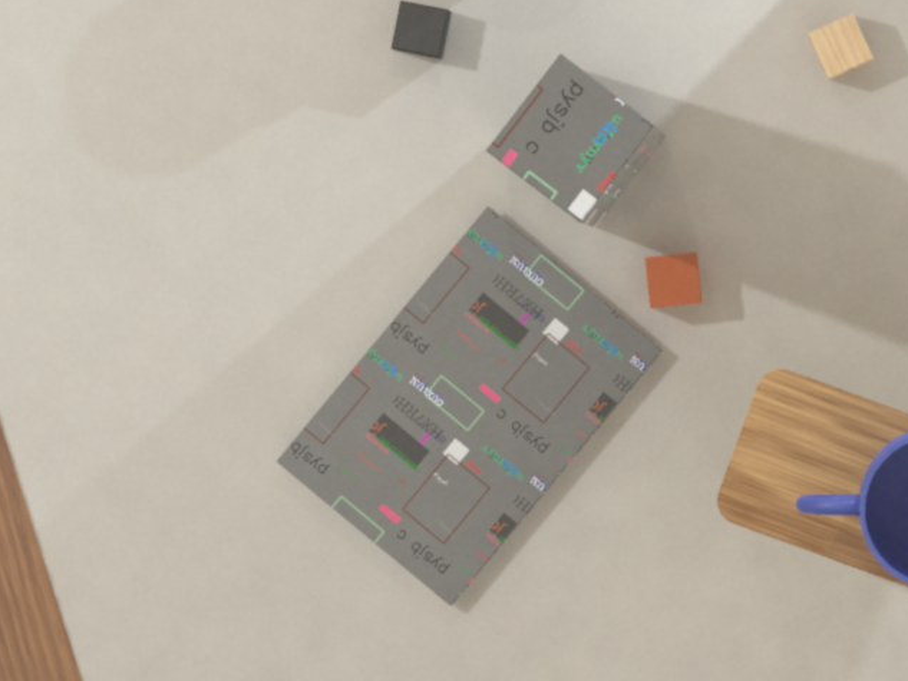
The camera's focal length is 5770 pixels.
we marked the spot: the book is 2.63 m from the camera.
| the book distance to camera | 2.63 m. |
